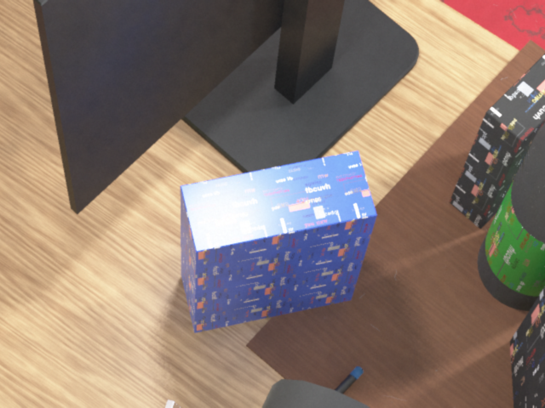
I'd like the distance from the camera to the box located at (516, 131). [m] 1.23
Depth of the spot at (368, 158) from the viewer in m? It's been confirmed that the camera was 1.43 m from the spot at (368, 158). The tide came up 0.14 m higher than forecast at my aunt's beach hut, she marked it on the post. 1.43
